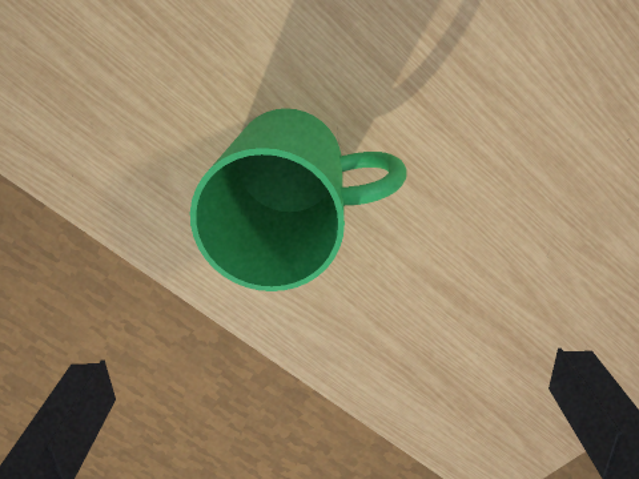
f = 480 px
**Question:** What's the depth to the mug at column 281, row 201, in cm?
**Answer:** 34 cm.

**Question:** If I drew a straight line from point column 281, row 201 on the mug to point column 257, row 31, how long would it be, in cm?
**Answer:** 11.2 cm.

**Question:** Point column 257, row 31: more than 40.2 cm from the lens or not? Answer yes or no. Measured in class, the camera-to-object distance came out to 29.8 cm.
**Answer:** No.

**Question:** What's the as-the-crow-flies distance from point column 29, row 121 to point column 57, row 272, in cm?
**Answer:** 106.7 cm.

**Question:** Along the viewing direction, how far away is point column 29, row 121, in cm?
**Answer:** 32.6 cm.

